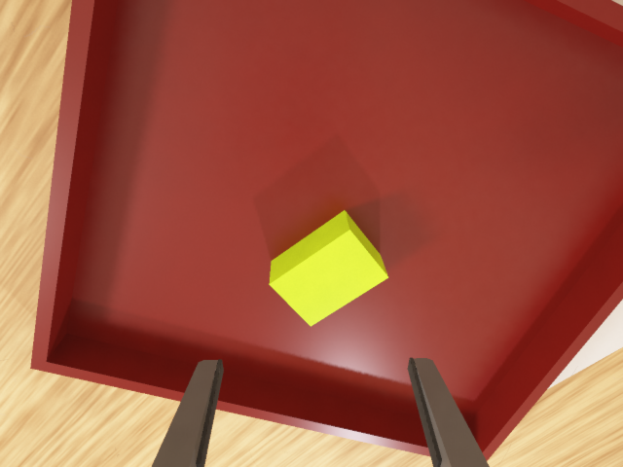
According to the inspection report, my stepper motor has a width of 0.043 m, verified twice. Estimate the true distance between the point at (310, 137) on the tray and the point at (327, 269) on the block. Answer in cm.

6.7 centimetres

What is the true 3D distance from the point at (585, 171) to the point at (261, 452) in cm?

28.5 centimetres

